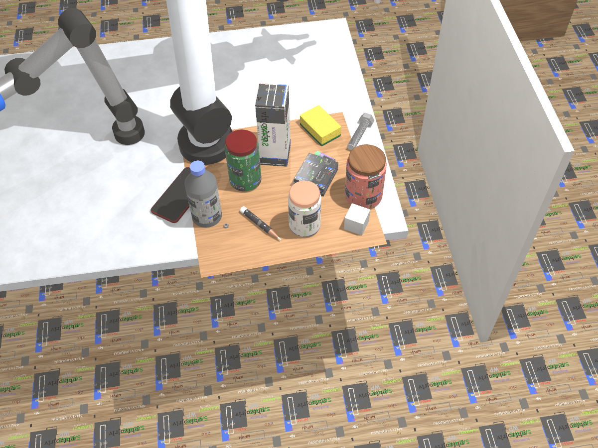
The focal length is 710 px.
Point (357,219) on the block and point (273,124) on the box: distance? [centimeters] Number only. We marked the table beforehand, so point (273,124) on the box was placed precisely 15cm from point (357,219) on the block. 15
